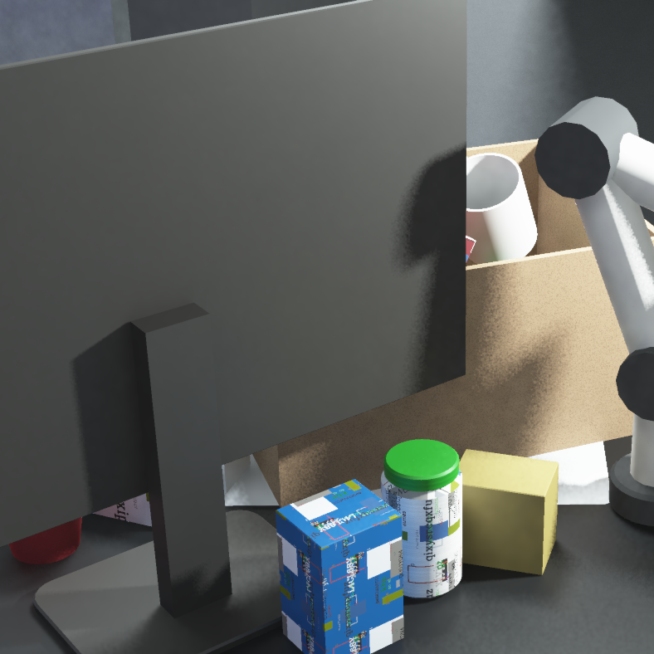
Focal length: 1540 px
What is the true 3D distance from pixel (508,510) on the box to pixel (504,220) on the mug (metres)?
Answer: around 0.34m
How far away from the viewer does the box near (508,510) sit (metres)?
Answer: around 1.36m
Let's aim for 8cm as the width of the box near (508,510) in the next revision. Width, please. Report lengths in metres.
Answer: around 0.09m
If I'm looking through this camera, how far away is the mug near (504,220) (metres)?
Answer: around 1.56m
